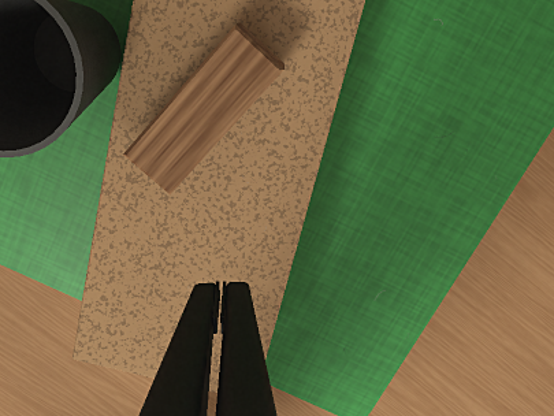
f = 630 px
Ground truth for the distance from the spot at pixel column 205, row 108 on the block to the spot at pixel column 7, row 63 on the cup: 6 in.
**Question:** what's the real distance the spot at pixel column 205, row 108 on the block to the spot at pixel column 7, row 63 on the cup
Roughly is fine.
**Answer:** 6 in

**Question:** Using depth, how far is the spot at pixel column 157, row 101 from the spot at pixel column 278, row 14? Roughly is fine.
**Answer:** About 3 in

